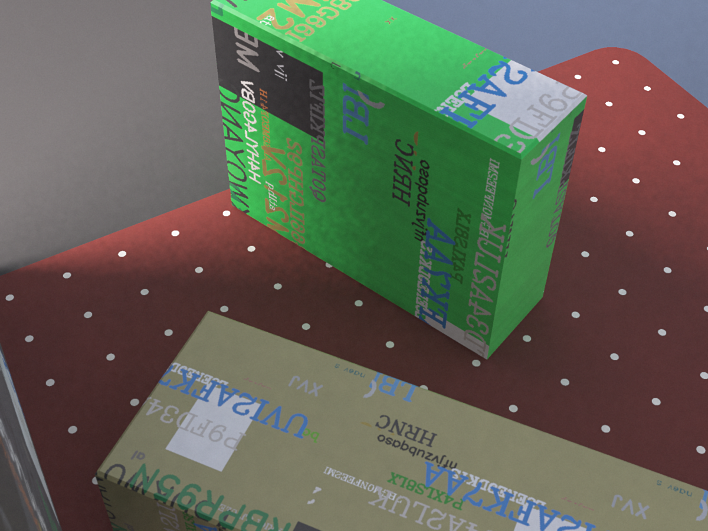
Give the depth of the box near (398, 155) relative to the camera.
25.7 cm
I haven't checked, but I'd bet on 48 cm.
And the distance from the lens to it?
25.7 cm
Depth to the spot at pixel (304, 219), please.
30.1 cm
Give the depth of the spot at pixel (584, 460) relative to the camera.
22.4 cm
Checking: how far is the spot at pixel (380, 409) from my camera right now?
23.2 cm
